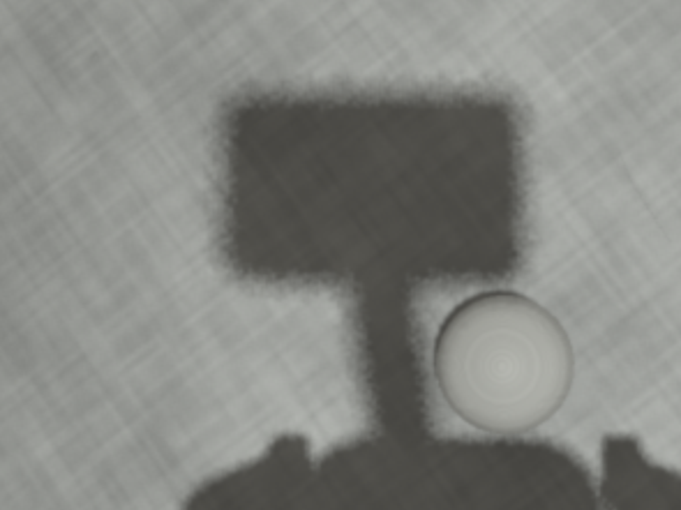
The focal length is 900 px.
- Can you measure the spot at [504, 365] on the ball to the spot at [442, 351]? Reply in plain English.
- The Euclidean distance from the spot at [504, 365] on the ball to the spot at [442, 351] measures 2.3 centimetres.
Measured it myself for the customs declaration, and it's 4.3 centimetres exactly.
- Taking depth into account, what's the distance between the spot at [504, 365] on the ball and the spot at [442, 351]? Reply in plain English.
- In the real scene, the spot at [504, 365] on the ball and the spot at [442, 351] are separated by 4.3 centimetres, point to point.
